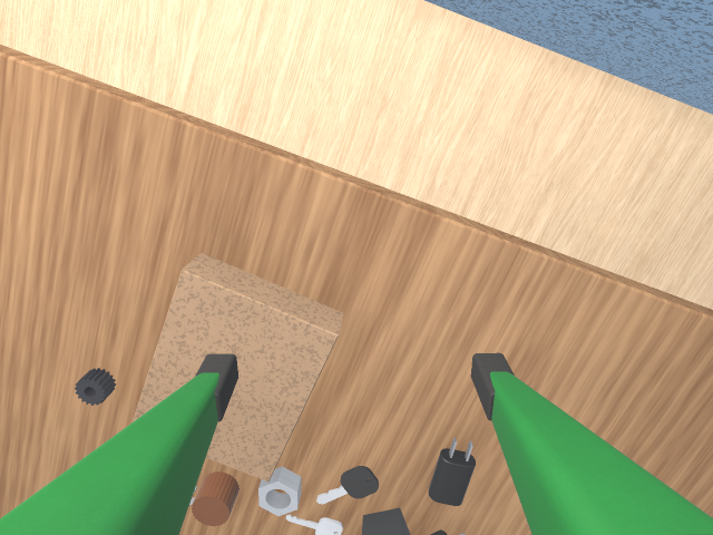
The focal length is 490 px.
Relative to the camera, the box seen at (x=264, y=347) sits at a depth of 33.3cm.
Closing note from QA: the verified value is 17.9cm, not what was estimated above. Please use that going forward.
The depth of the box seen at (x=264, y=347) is 17.9cm.
